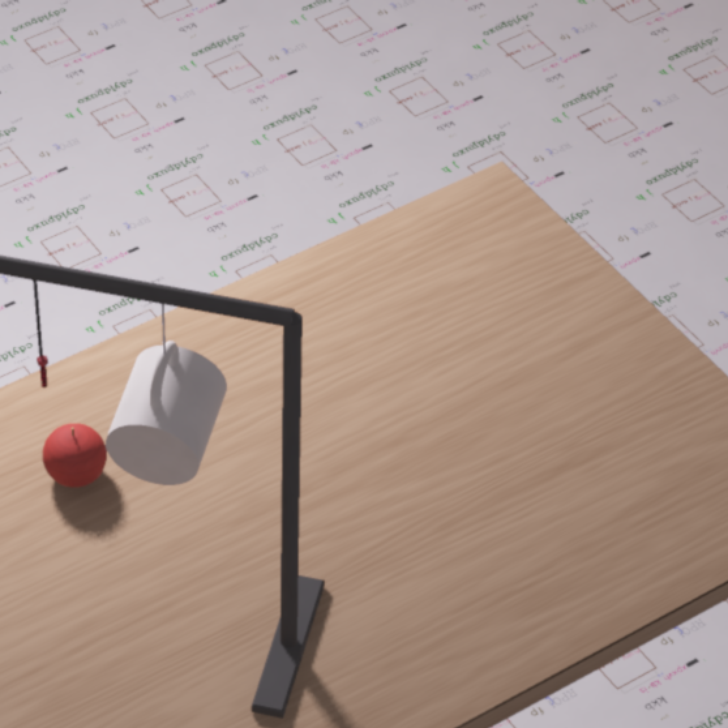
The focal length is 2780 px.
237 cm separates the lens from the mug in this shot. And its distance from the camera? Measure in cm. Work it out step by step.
Distance from the camera ≈ 237.0 cm (from the question)
There's nothing to calculate: the depth is 237.0 cm.
